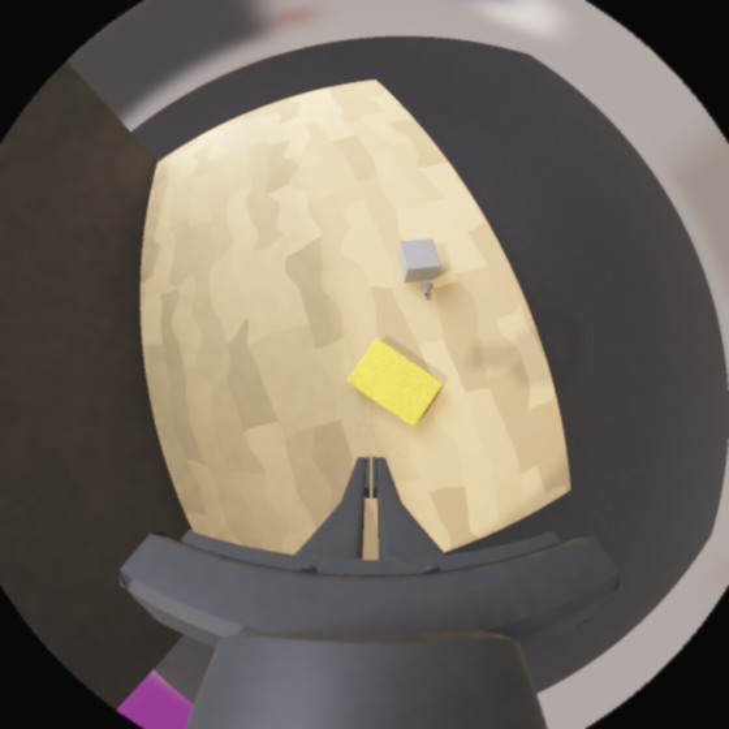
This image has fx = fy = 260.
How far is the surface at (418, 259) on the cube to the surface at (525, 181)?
Just about 180.5 cm.
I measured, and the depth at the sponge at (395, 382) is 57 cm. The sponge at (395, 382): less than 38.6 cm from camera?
nope
